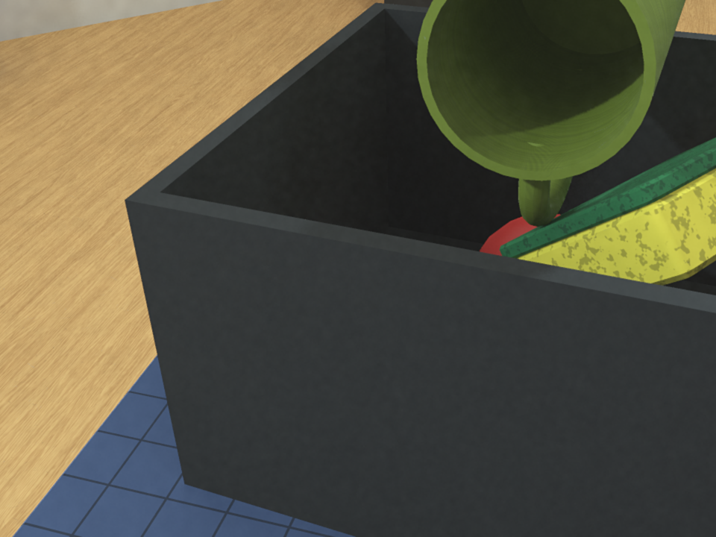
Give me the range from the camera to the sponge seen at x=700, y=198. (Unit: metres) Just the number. 0.257
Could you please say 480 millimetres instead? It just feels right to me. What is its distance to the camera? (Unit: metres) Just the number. 0.257
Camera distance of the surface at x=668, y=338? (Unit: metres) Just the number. 0.209
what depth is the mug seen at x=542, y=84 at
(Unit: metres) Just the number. 0.309
